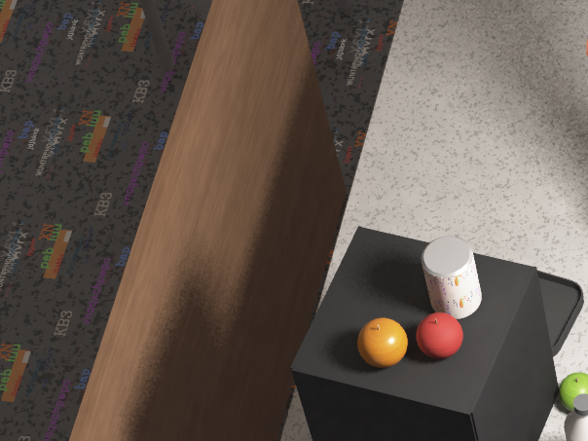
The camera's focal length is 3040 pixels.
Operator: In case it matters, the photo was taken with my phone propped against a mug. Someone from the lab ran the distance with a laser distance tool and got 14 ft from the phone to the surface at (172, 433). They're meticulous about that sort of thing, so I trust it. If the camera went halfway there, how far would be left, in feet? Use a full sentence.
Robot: That would be 7 ft.
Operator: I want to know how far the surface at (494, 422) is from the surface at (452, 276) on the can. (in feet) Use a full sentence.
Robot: From the surface at (452, 276) on the can to the surface at (494, 422) it is 0.7 ft.
